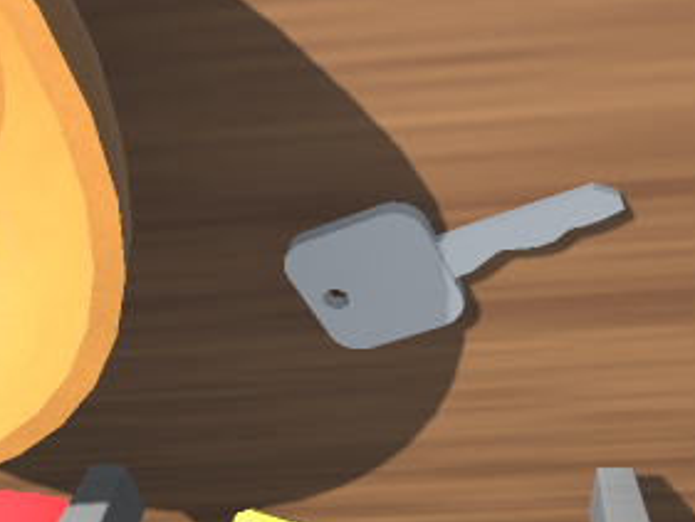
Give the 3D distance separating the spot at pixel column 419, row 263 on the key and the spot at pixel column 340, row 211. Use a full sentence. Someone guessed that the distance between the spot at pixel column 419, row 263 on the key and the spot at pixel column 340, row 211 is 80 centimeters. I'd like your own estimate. A straight line from the spot at pixel column 419, row 263 on the key to the spot at pixel column 340, row 211 would be 1.4 centimeters long.
